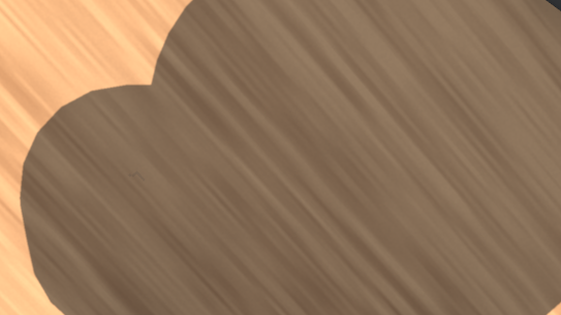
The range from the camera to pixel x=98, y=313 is 137 mm.
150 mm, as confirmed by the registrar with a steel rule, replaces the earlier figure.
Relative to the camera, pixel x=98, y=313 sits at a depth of 150 mm.
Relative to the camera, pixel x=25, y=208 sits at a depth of 146 mm.
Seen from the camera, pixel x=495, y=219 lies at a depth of 147 mm.
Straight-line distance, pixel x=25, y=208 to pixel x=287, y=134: 72 mm.
